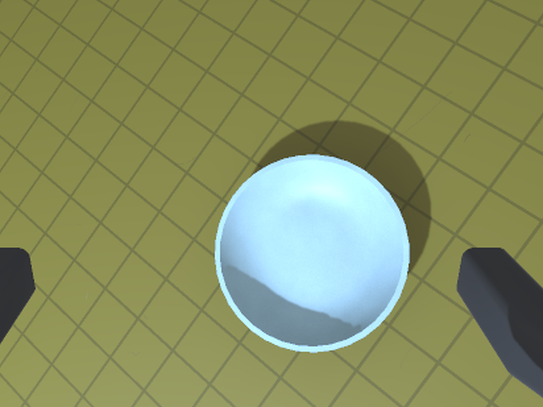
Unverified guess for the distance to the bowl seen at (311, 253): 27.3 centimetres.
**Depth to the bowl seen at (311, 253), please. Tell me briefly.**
32 centimetres from the camera.

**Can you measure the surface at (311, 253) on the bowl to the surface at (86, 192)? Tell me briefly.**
I'd say 16.1 centimetres.

